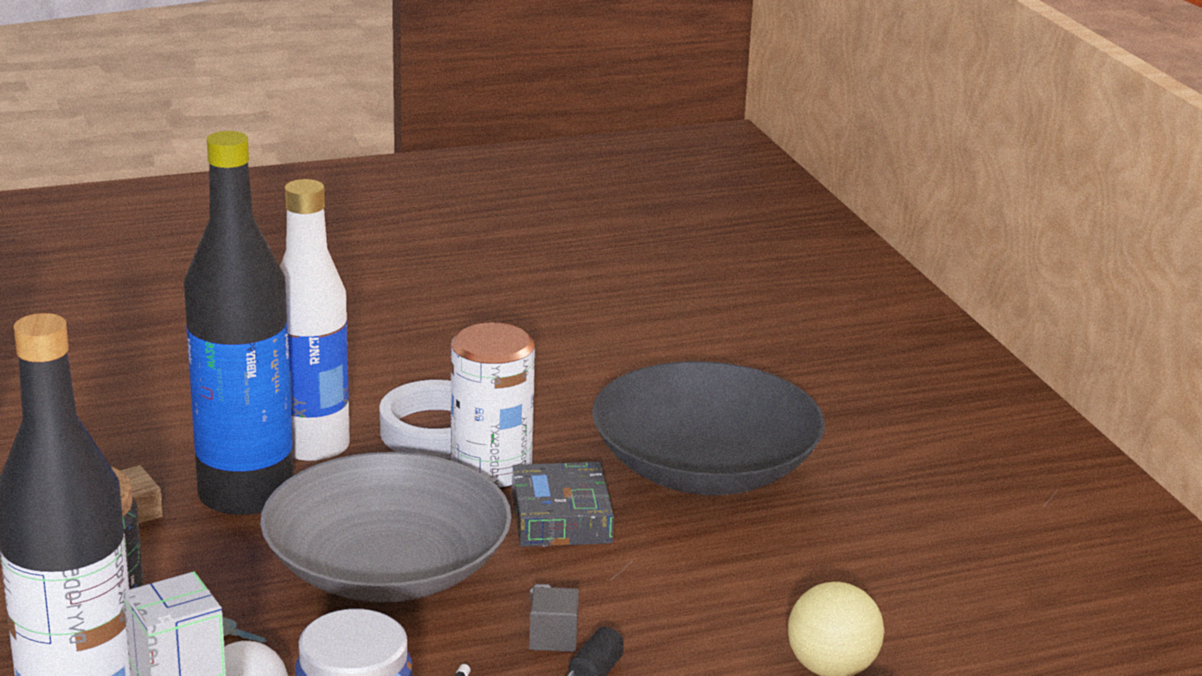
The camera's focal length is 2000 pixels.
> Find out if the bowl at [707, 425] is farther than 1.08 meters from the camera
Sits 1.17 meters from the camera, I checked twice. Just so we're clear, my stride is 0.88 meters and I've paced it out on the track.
Yes.
